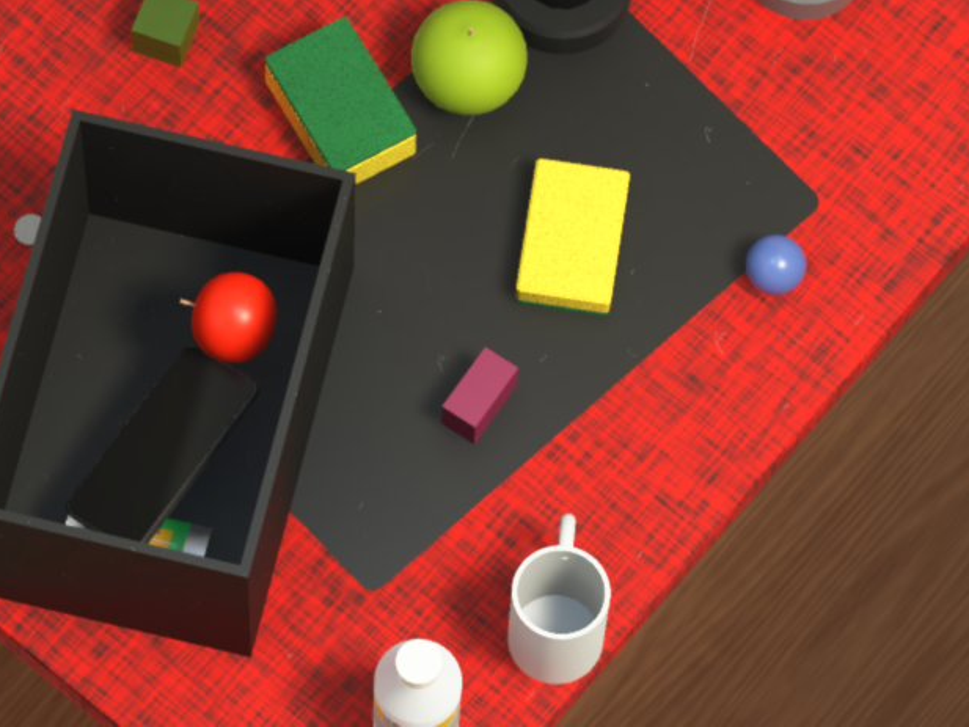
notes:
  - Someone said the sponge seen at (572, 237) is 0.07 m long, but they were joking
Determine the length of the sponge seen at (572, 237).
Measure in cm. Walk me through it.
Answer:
Depth: about 391.9 cm
Opposite edges: (561, 308), (583, 165)
Size in pixels = sqrt((583 - 561)^2 + (308 - 165)^2) = 145 px
Focal length: about 5530 px
True size = depth * size in pixels / focal length = 391.9 * 145 / 5530 = 10.3 cm
